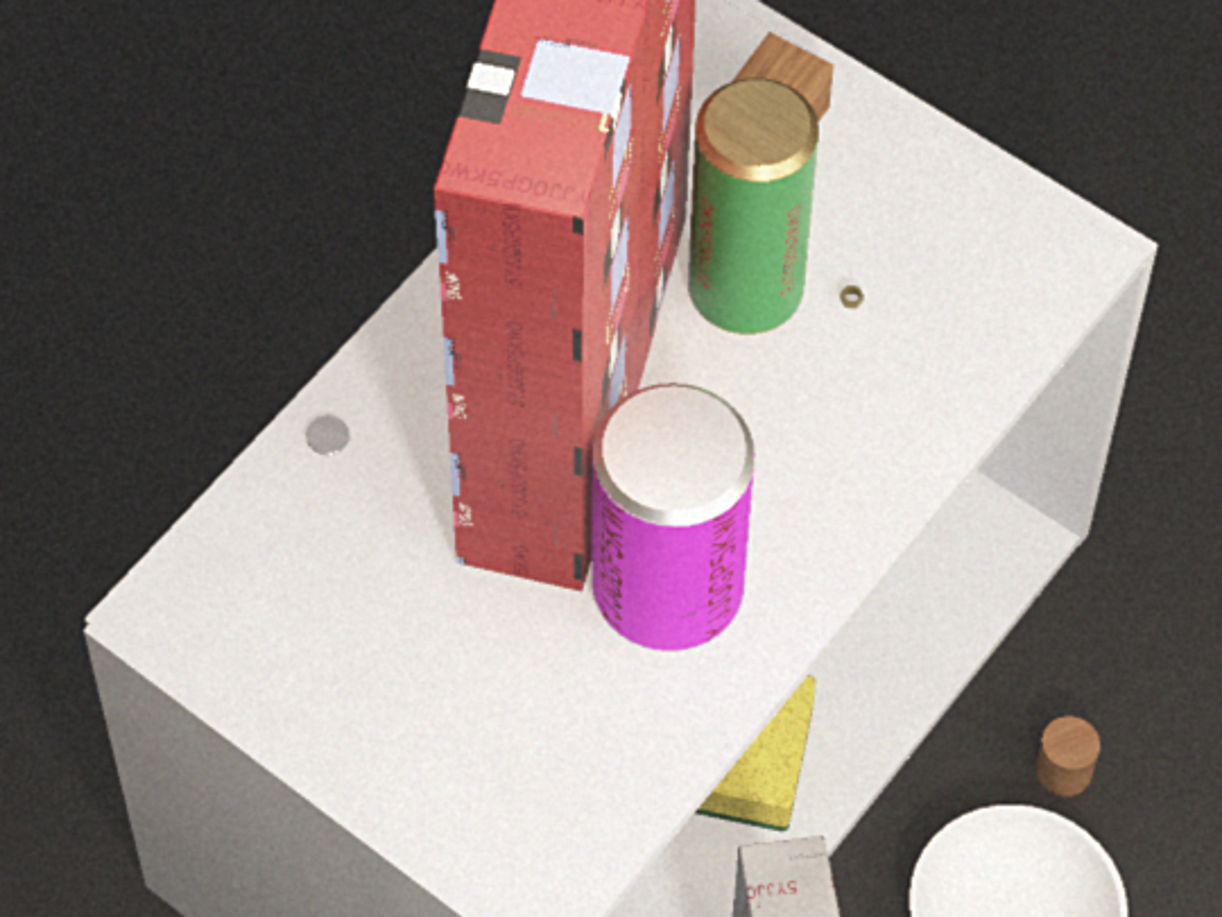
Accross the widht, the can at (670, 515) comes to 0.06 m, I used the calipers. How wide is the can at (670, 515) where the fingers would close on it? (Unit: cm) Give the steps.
True span = 6.0 cm (from the question)
No estimate is needed, so the answer is 6.0 cm.
